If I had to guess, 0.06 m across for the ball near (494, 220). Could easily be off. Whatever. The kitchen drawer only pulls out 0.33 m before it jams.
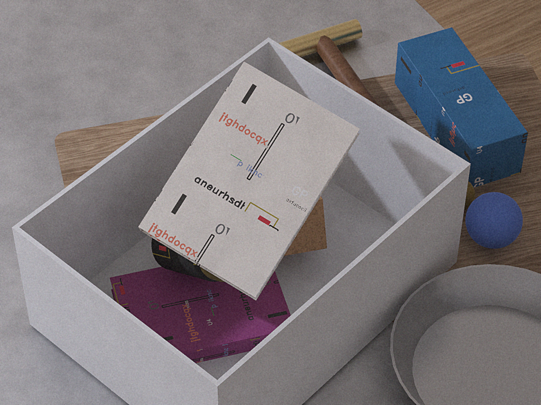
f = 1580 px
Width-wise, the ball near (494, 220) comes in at 0.07 m.
